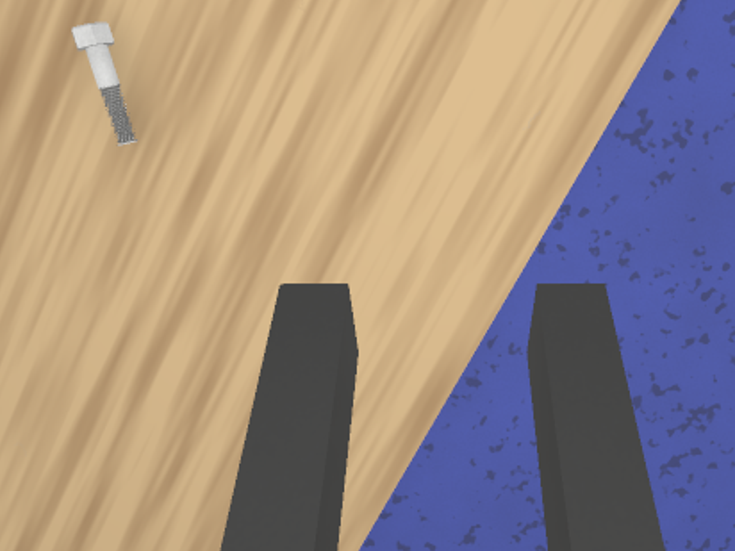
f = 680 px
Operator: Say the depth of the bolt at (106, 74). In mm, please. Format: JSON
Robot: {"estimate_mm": 196}
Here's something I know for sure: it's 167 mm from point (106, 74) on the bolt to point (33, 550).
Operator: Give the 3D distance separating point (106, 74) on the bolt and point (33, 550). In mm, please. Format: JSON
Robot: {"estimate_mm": 167}
